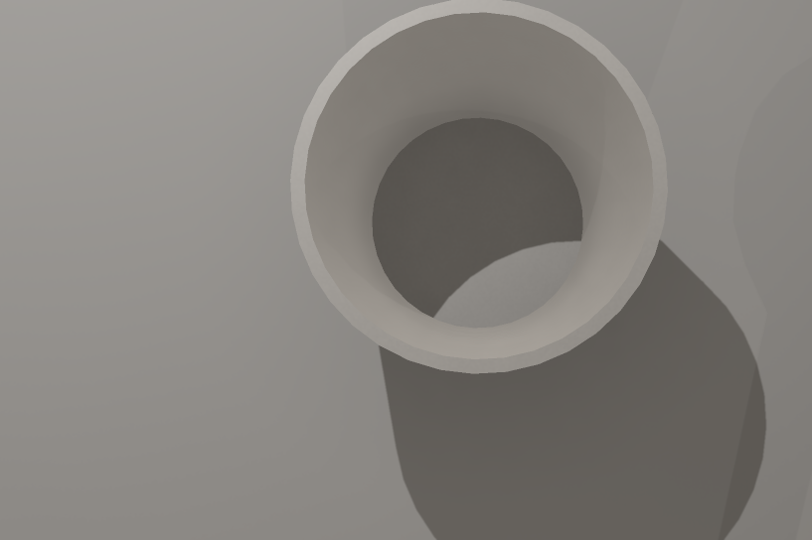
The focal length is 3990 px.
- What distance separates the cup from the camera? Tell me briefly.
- 93.1 cm from the camera.
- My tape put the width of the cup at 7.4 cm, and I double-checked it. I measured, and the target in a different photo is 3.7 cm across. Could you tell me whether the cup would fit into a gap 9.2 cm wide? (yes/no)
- yes
